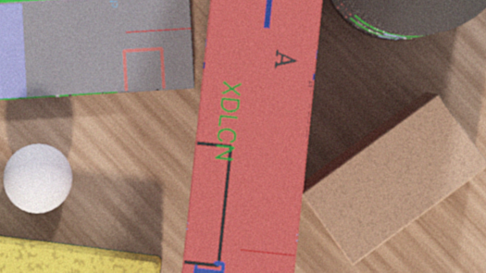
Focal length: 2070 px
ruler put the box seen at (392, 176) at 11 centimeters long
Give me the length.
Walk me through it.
Physical size: about 11.0 cm (from the question)
Answer: 11.0 cm
